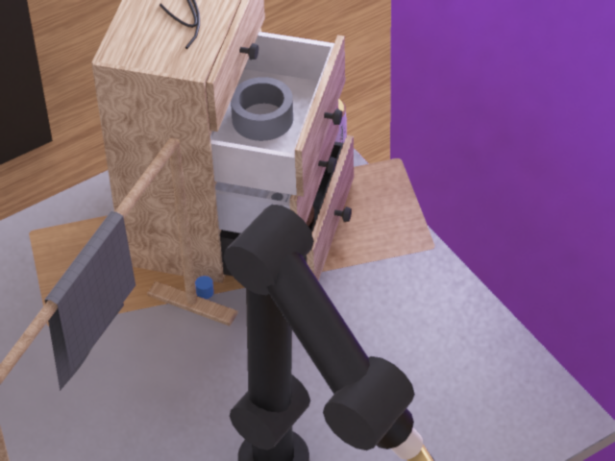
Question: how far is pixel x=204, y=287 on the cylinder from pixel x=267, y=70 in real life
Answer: Approx. 0.39m.

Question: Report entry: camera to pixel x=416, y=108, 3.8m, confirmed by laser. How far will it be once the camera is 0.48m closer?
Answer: 3.32m.

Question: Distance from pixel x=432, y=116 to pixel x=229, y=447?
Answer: Approx. 0.95m.

